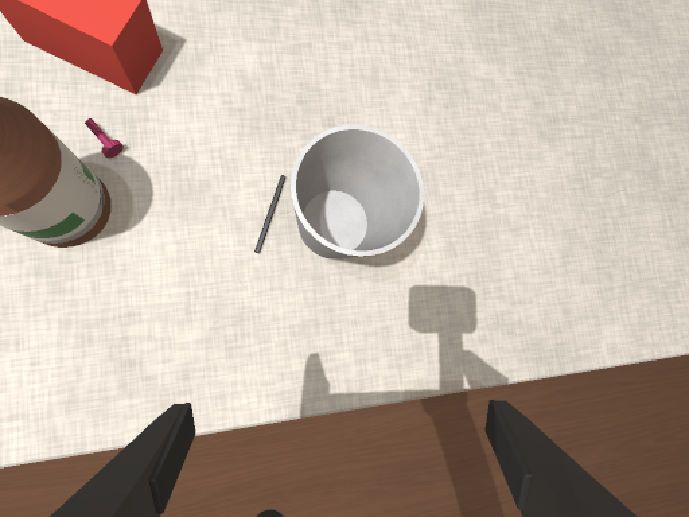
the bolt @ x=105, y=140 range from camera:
308 millimetres
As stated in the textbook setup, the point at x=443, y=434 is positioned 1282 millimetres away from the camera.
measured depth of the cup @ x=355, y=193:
336 millimetres
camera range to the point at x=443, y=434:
1282 millimetres
